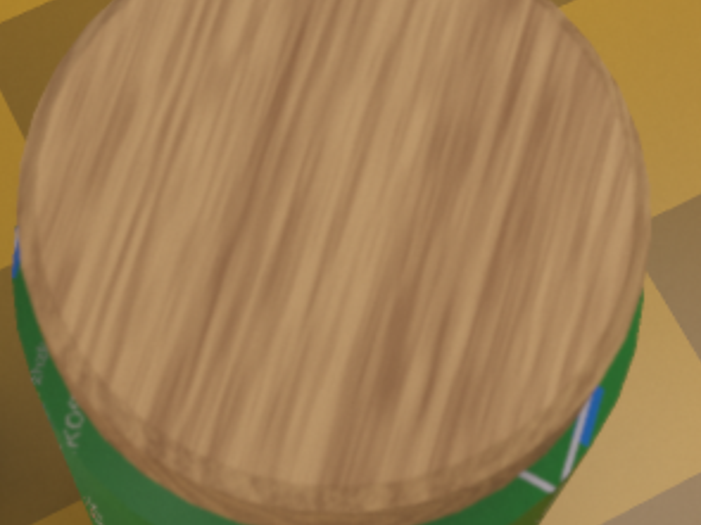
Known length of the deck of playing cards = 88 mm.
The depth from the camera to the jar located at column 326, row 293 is 179 mm.
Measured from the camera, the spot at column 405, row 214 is 182 mm away.
